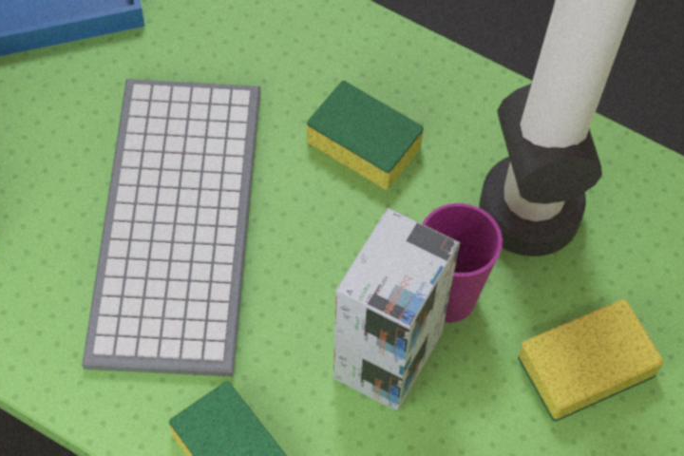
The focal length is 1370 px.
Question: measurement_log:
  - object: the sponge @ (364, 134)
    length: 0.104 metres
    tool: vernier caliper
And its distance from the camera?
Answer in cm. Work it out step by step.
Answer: Physical size: about 10.4 cm, as given
Endpoints: (320, 107), (409, 161)
Apparent size = sqrt((409 - 320)^2 + (161 - 107)^2) = 104 px
Depth = focal length * physical size / apparent size = 1370 * 10.4 / 104 = 137.0 cm
